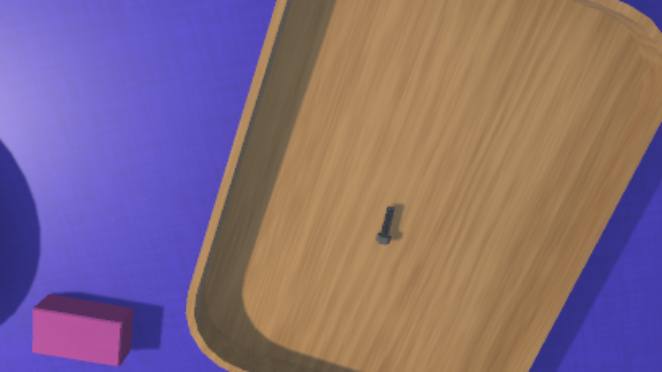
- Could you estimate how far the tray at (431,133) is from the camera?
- roughly 32.1 cm
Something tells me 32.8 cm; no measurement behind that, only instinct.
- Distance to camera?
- roughly 32.1 cm
